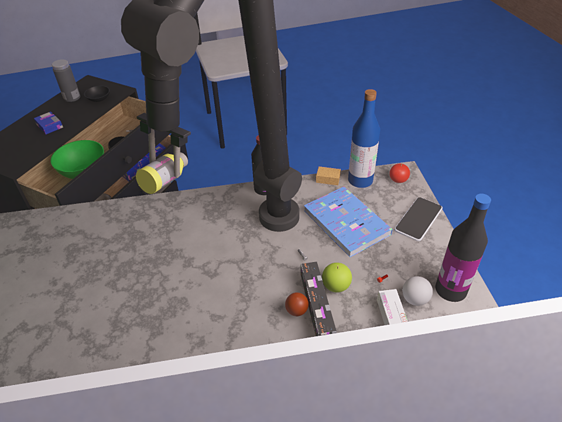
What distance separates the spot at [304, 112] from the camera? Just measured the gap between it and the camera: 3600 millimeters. 3600 millimeters
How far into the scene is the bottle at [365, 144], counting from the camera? 1580 millimeters
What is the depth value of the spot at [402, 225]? 1562 millimeters
